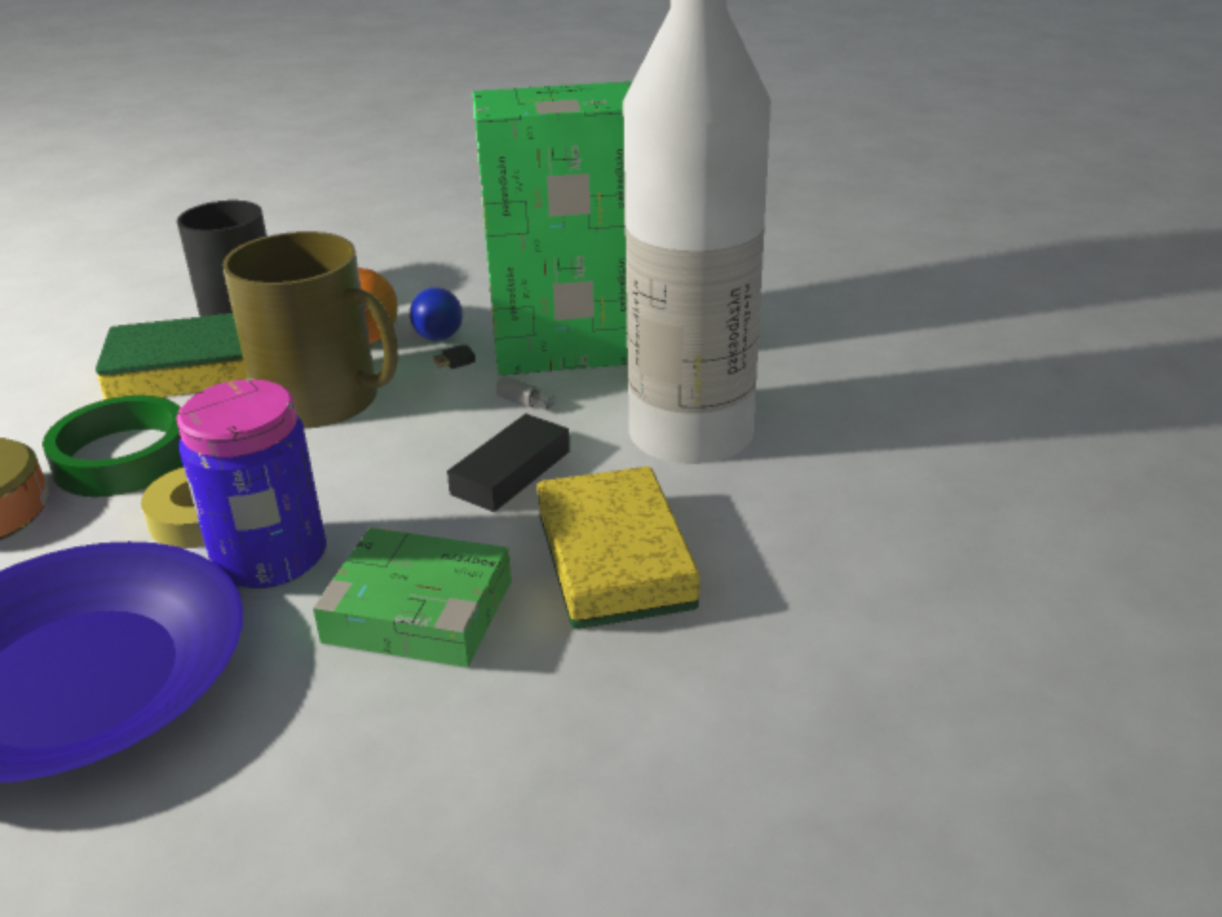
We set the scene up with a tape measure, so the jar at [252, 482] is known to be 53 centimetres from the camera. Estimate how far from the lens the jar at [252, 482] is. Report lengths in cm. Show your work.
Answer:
Depth = 53.0 cm (given)
Answer: 53.0 cm
